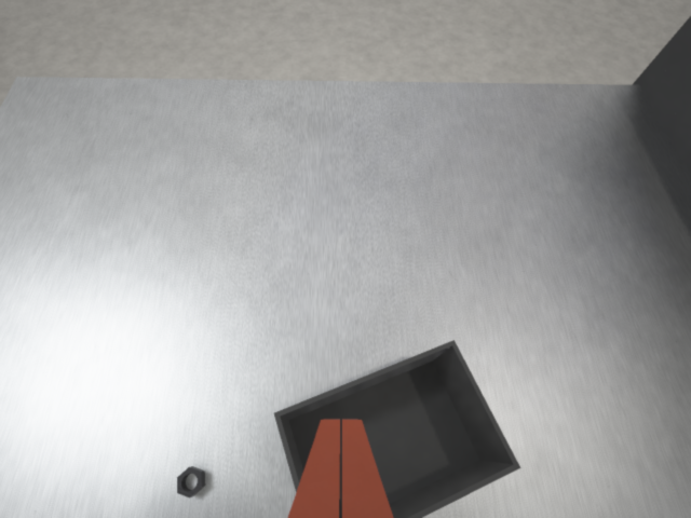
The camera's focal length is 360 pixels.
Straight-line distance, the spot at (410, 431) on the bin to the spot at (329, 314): 13.1 cm.
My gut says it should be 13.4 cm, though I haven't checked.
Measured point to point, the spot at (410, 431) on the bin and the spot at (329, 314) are 13.1 cm apart.
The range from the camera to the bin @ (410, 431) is 32.5 cm.
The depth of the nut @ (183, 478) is 29.7 cm.
